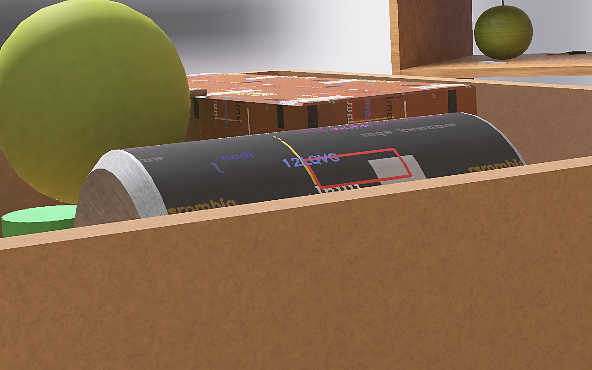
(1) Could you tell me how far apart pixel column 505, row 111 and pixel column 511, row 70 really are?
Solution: I get 105.7 cm.
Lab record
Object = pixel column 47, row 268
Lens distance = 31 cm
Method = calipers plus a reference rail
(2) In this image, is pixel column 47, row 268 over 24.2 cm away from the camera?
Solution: yes
